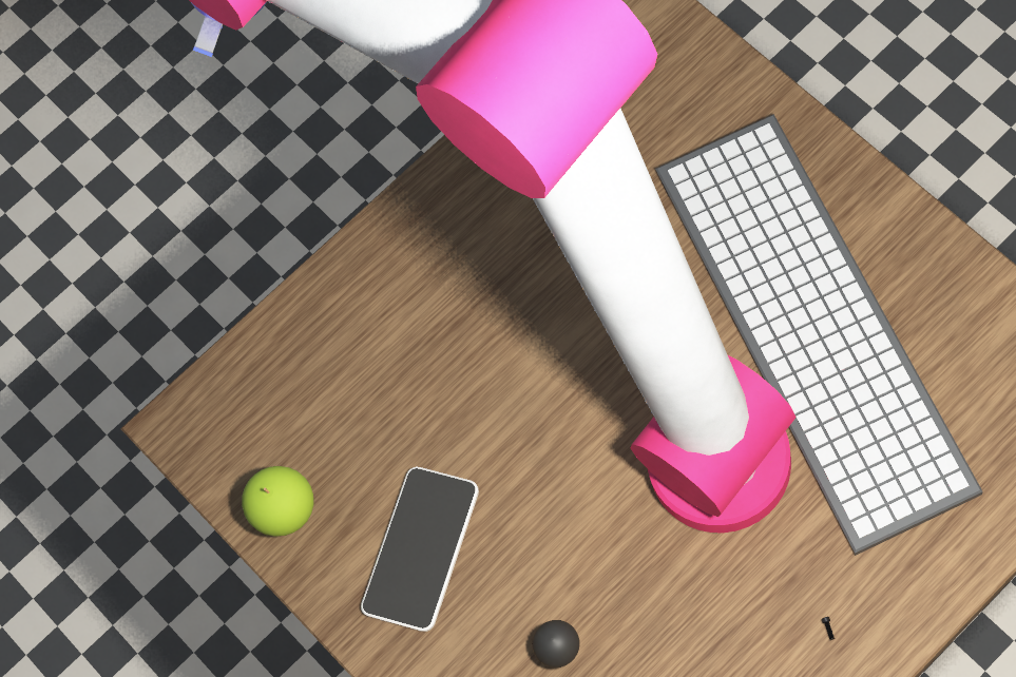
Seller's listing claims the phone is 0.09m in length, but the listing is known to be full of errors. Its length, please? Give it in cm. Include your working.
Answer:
Distance from the camera ≈ 168.1 cm
Edges: (394, 623), (444, 474)
Size in the image = √((444 − 394)² + (623 − 474)²) = 157 px
Focal length ≈ 1810 px
Real size = distance from the camera × size in the image ÷ focal length = 168.1 × 157 ÷ 1810 = 14.6 cm
